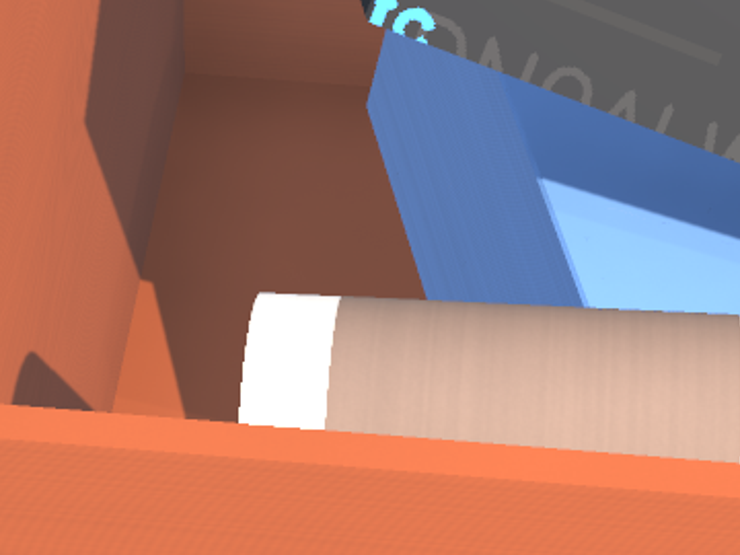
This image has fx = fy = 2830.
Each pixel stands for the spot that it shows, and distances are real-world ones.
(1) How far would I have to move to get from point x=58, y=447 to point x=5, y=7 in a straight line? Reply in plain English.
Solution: My estimate is 13.4 cm.
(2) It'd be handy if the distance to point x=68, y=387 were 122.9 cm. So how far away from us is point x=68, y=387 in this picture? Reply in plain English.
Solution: The camera is 67.9 cm from point x=68, y=387.
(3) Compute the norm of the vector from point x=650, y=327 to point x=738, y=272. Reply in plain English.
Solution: About 9.6 cm, straight-line.
